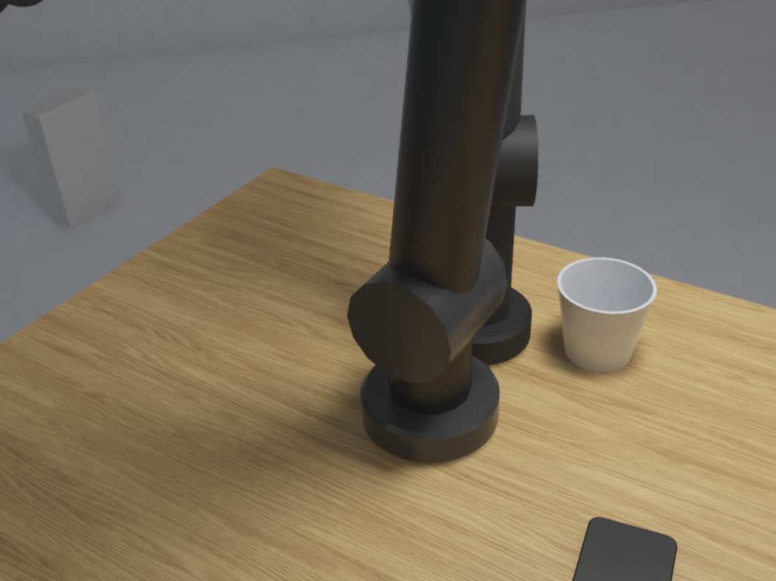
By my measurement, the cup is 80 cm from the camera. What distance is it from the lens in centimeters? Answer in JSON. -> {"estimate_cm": 80}
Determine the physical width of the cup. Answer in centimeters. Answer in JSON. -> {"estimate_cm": 7.7}
